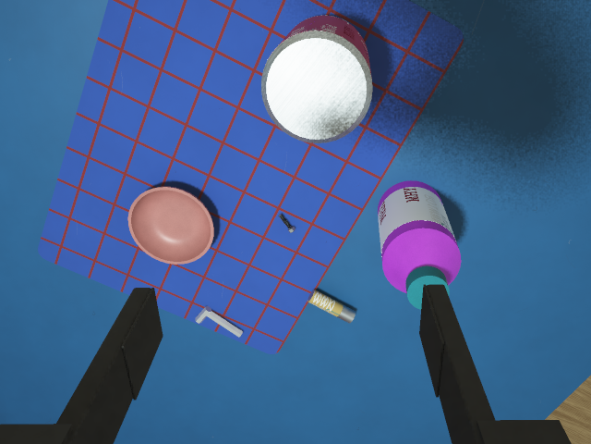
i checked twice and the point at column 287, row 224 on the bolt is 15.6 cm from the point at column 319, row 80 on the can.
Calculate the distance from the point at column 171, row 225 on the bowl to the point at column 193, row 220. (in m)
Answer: Roughly 0.019 m
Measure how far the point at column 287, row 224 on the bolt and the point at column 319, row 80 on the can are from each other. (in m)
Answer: 0.156 m
